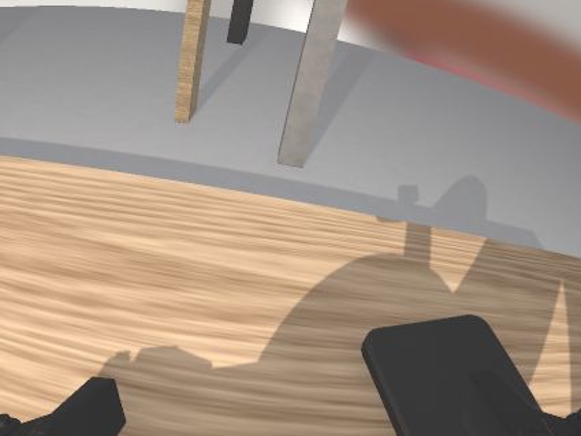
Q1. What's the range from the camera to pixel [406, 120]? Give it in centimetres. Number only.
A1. 236.4

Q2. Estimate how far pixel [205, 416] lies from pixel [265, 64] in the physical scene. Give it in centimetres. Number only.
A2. 282.5

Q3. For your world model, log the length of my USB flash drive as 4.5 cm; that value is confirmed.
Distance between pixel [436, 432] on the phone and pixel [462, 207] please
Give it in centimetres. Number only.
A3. 165.8

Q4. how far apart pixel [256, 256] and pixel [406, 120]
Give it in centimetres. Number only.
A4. 236.8

